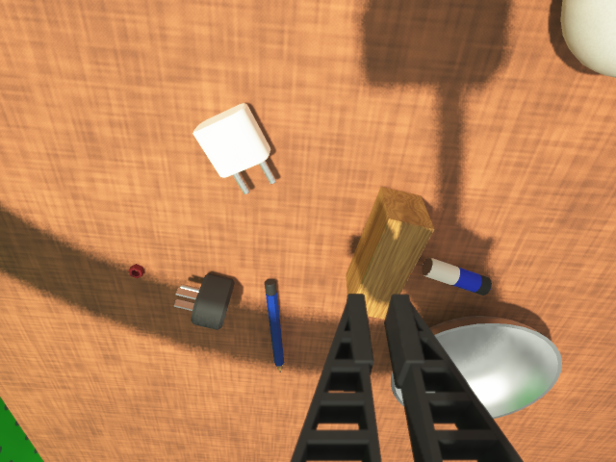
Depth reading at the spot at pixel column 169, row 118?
About 23 cm.
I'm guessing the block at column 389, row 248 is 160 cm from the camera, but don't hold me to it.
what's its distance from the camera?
Looks like 22.9 cm.
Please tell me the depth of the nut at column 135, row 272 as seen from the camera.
It's 30 cm away.
